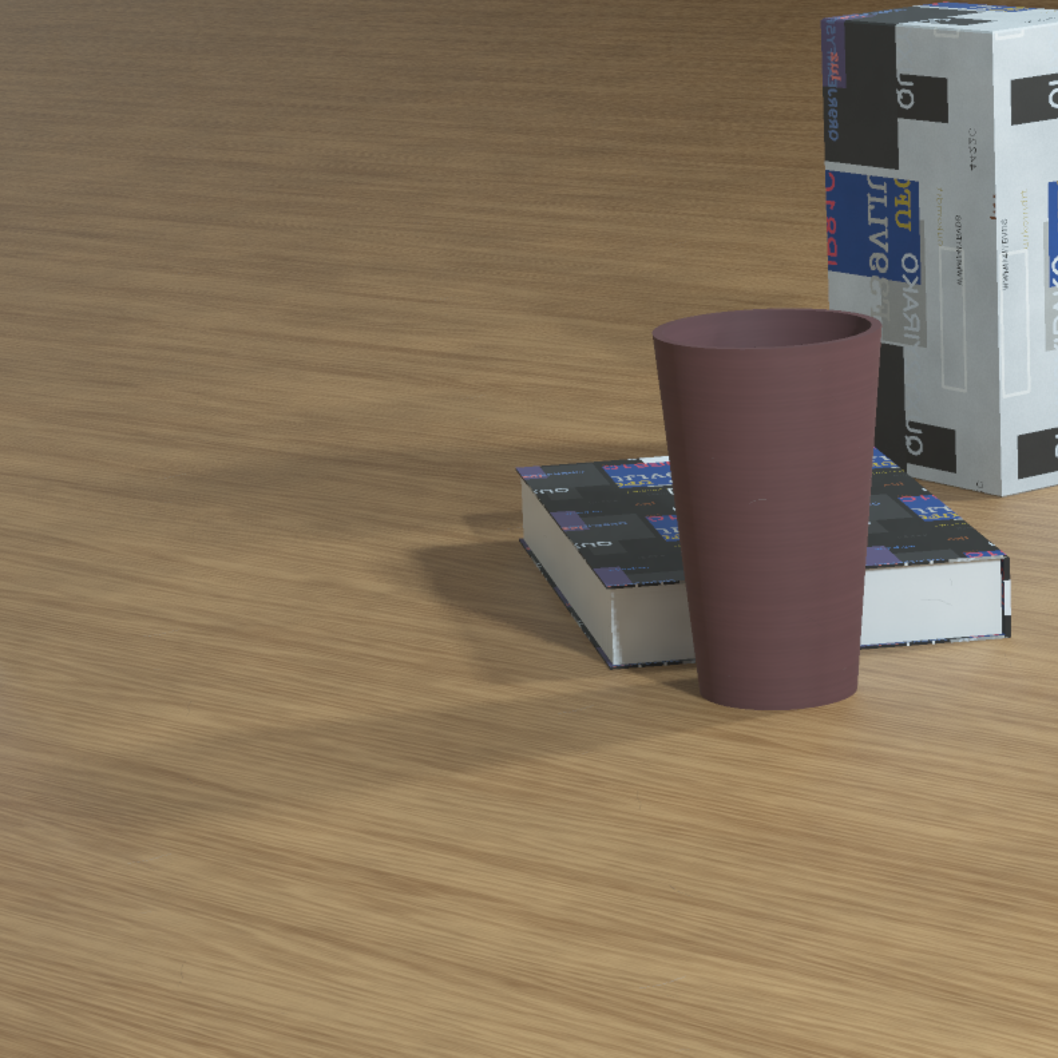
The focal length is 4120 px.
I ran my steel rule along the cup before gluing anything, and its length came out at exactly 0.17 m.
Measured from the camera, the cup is 1.65 m away.
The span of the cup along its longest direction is 0.17 m.
